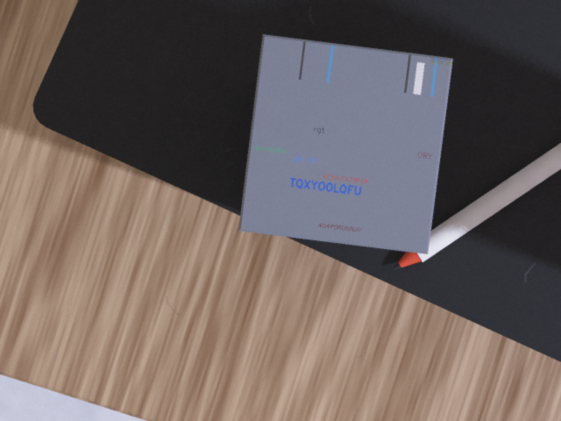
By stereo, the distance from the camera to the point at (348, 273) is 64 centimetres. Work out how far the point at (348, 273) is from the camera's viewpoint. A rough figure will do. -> 64 centimetres
